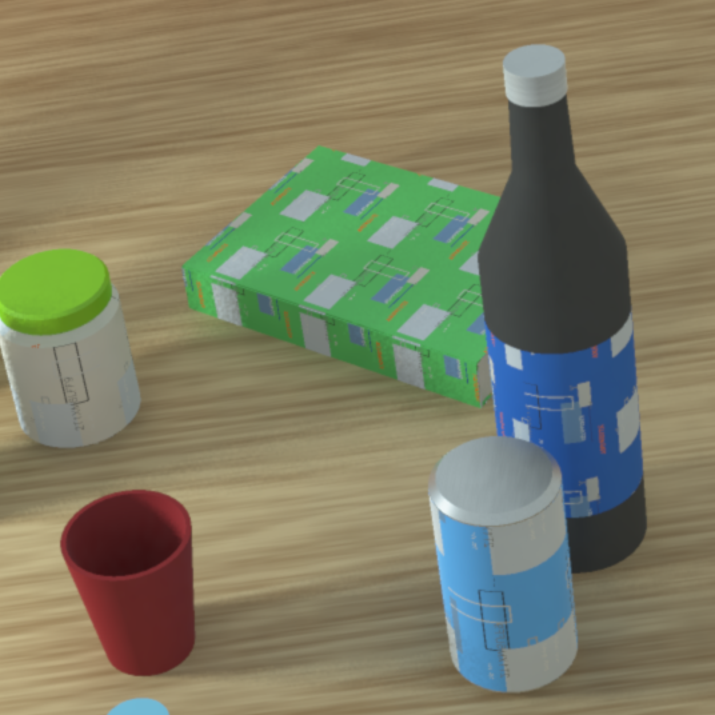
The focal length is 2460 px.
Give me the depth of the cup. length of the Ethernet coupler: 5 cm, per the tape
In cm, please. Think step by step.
Real span ~ 9.6 cm
Endpoints: (124, 491), (130, 674)
Apparent span = sqrt((130 - 124)**2 + (674 - 491)**2) = 183 px
Depth = focal length * real span / apparent span = 2460 * 9.6 / 183 = 129.0 cm
